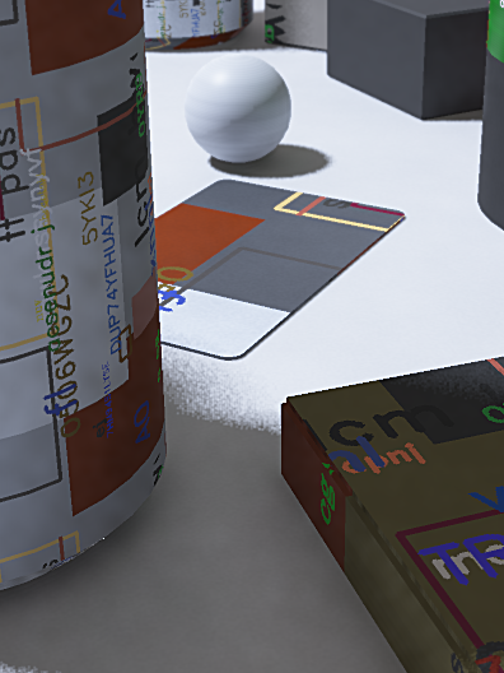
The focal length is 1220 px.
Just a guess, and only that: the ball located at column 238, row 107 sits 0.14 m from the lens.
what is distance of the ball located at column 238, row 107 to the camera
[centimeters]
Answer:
32 cm
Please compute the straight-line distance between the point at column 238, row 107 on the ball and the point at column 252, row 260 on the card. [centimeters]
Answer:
6 cm
